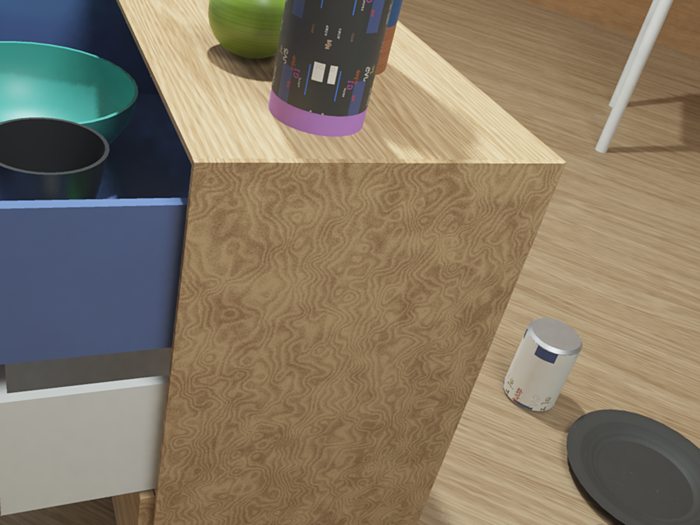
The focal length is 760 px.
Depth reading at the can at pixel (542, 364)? about 38.9 in
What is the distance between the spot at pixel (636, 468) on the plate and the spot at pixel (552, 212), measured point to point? about 26.6 in
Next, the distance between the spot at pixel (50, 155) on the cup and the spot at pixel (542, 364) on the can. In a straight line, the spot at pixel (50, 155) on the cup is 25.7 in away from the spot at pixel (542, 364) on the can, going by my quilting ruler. 25.7 in
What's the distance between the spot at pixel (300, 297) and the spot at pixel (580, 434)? about 23.6 in
